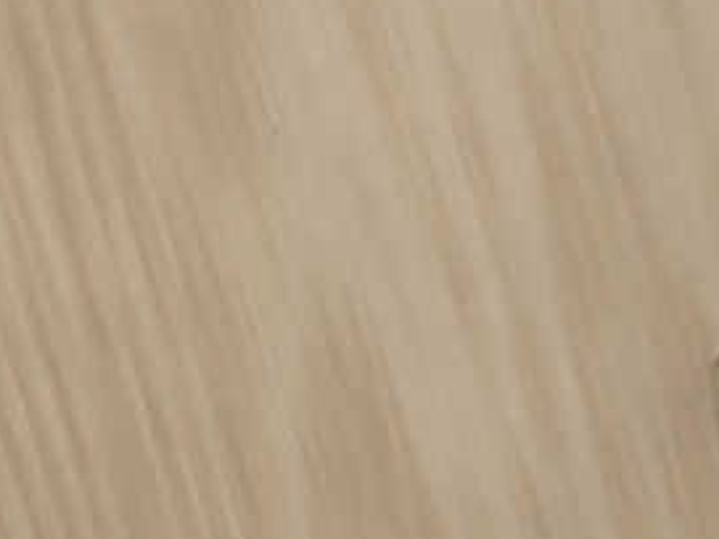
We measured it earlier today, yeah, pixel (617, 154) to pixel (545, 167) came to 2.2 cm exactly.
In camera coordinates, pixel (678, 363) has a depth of 39.6 cm.
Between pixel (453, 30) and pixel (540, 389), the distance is 11.2 cm.
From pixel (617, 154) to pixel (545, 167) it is 2.2 cm.
